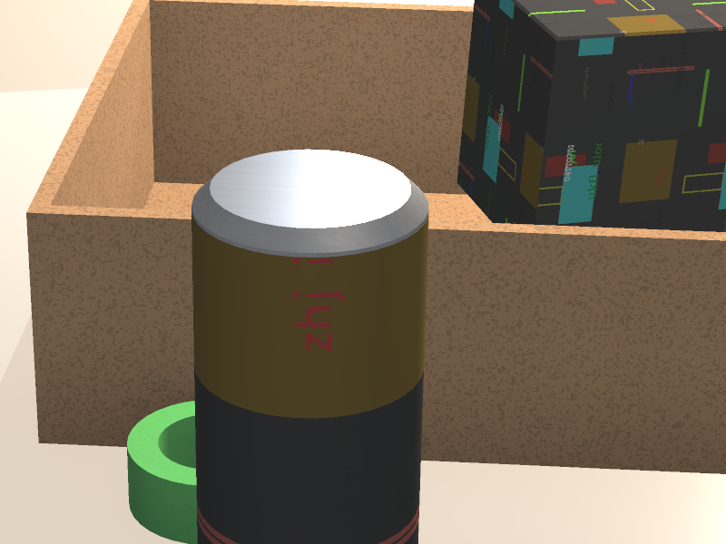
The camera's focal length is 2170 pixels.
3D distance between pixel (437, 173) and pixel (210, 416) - 13.1 in.
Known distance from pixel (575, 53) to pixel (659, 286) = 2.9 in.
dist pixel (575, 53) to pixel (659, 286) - 2.9 in.
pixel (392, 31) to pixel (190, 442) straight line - 8.6 in.
